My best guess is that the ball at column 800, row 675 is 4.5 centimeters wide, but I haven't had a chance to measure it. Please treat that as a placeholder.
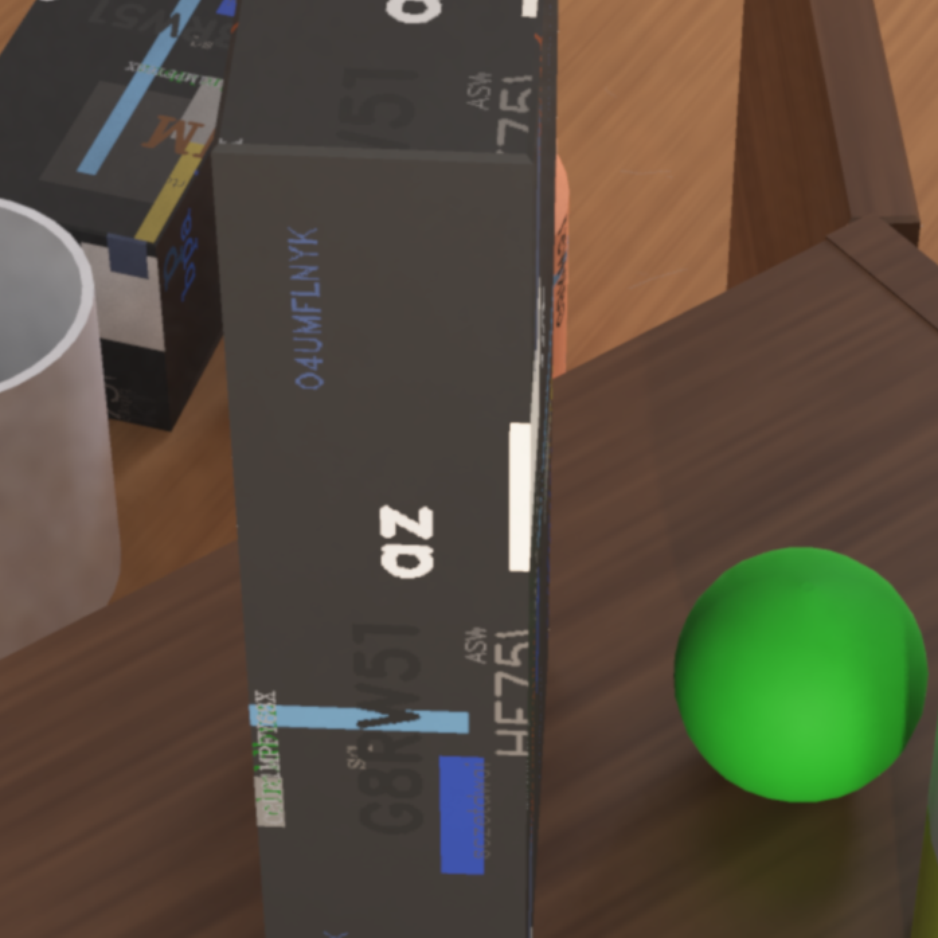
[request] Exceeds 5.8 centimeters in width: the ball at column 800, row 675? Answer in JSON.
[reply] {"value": false}
